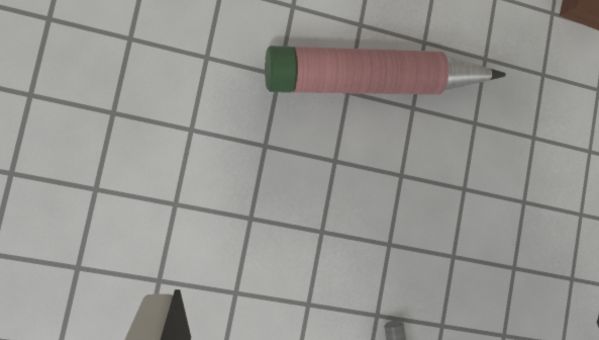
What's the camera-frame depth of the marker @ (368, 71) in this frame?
25.7 centimetres
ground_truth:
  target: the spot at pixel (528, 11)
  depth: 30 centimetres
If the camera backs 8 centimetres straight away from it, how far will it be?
38 centimetres
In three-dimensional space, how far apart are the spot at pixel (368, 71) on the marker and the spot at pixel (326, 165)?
4.5 centimetres
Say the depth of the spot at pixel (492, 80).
29.4 centimetres
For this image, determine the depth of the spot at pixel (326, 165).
27.6 centimetres
